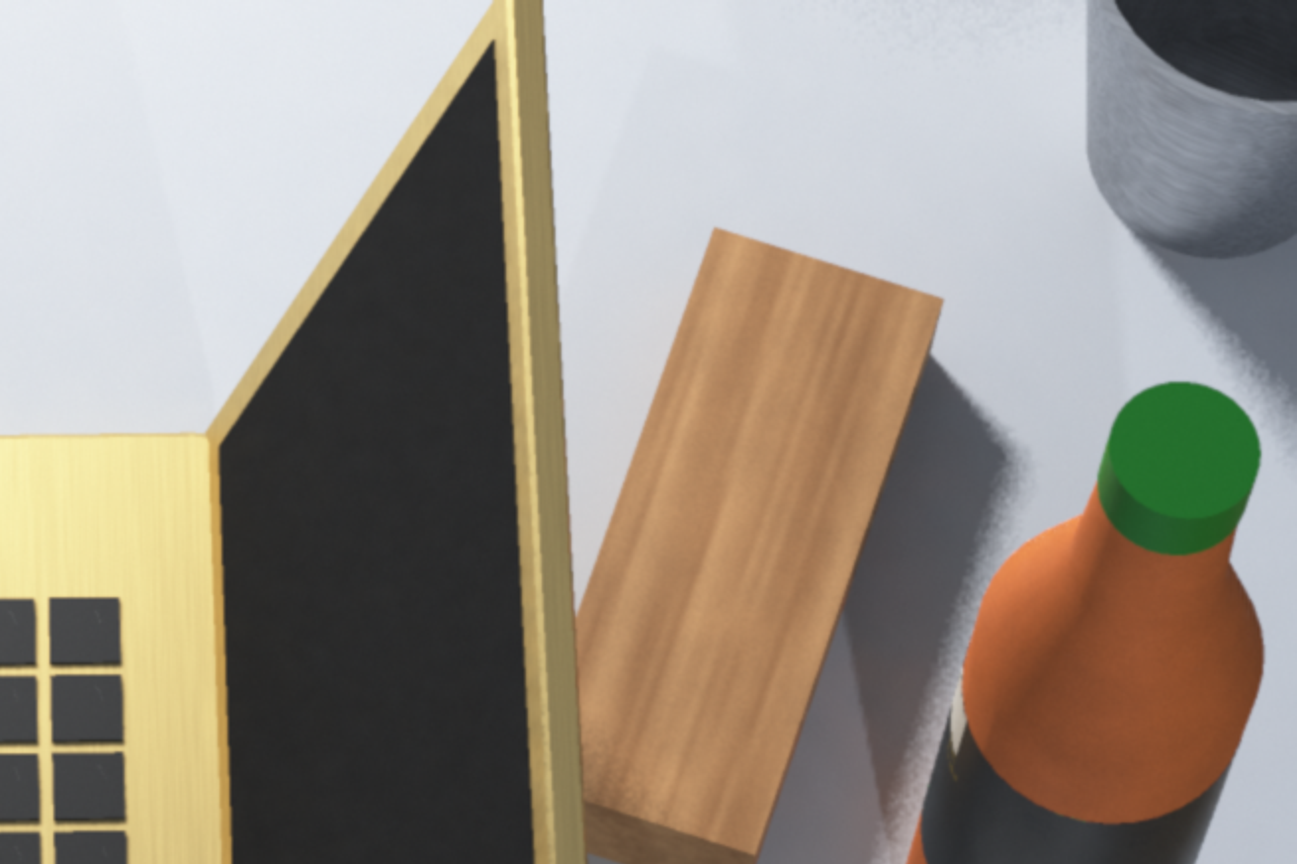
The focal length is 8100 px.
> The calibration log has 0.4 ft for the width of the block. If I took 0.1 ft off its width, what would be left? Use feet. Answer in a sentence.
That would be 0.3 ft.
